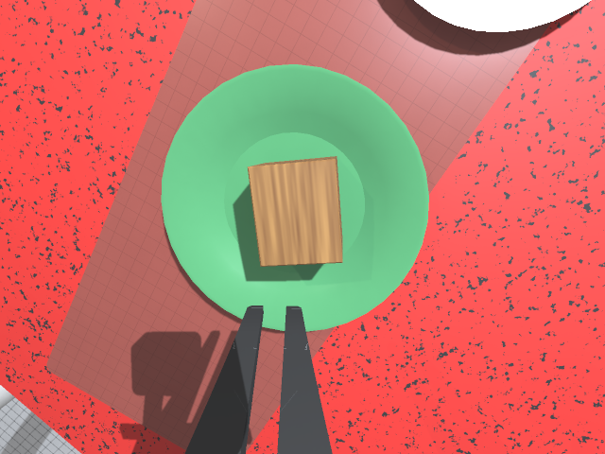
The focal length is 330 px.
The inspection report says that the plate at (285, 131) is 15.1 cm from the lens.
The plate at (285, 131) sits 15.1 cm from the camera.
